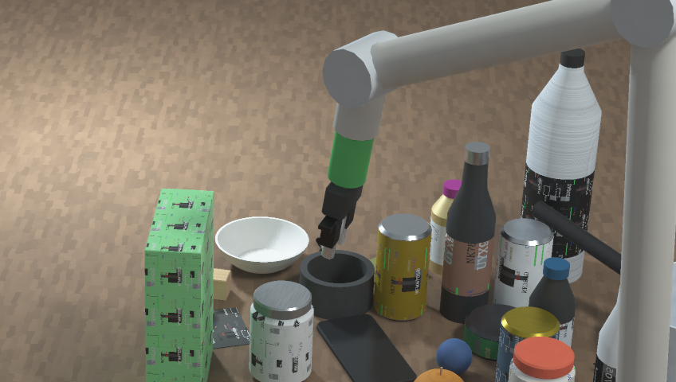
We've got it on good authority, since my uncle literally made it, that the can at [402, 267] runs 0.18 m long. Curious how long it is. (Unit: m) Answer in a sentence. I'll go with the given 0.18 m.
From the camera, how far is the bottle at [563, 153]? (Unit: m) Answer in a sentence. The camera is 2.91 m from the bottle at [563, 153].
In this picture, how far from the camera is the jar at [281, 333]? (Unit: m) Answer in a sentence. The depth is 2.65 m.
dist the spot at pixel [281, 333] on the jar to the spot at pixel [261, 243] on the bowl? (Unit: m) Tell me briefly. Straight line: 0.46 m.
